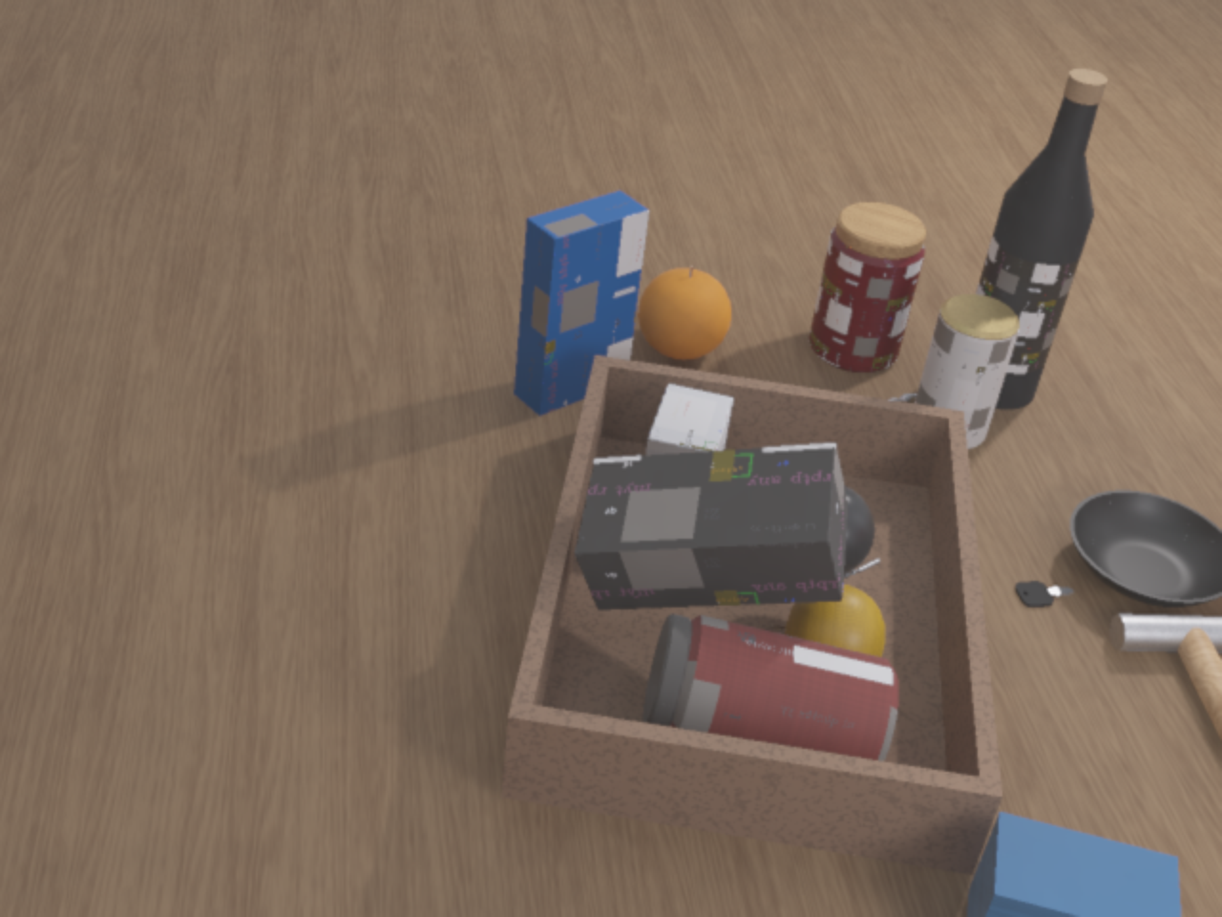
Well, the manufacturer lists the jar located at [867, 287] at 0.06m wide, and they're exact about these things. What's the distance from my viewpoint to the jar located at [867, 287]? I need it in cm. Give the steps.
Actual size ~ 6.0 cm (your figure)
Opposite edges: (822, 276), (911, 298)
Apparent size = sqrt((911 - 822)**2 + (298 - 276)**2) = 92 px
Focal length ~ 1530 px
Distance from the camera = focal length * actual size / apparent size = 1530 * 6.0 / 92 = 99.8 cm
